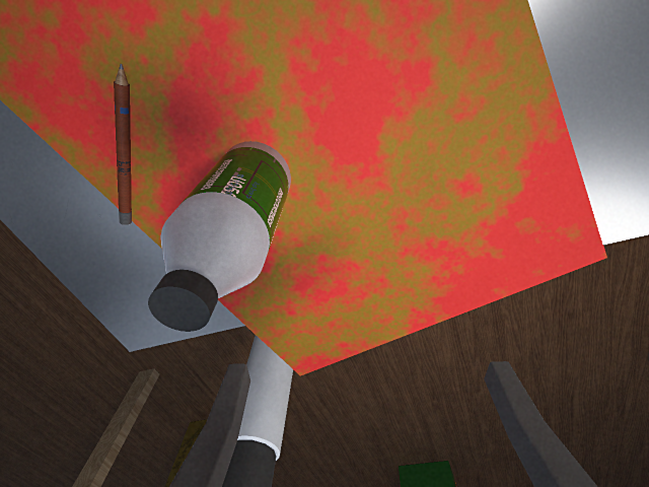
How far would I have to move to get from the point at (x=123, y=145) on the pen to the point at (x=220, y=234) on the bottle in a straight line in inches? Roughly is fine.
about 7 in
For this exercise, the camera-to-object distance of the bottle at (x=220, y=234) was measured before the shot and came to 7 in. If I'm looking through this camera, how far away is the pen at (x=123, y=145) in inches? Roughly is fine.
about 11 in
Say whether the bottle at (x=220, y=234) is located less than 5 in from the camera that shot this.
nope
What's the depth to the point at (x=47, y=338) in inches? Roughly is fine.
about 57 in
